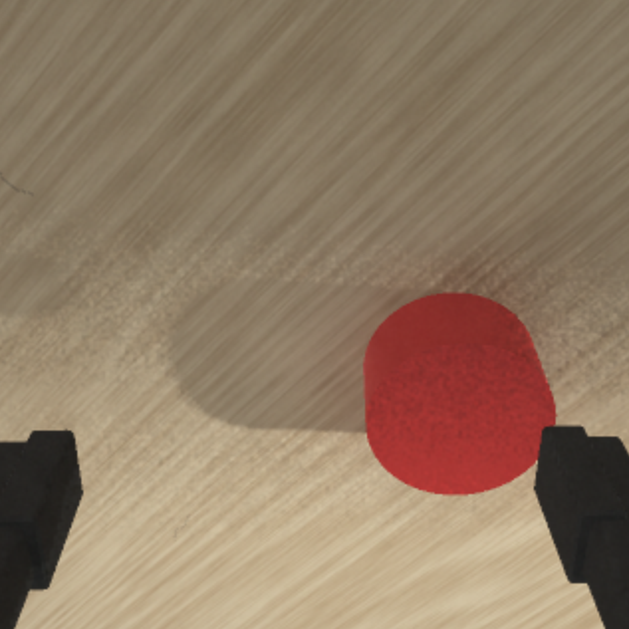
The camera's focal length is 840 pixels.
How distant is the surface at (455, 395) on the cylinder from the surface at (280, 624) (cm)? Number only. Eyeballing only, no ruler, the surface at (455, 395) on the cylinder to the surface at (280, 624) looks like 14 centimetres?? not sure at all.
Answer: 10.7
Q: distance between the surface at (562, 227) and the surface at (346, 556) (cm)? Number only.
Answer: 10.9
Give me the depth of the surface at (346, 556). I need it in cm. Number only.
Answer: 23.2
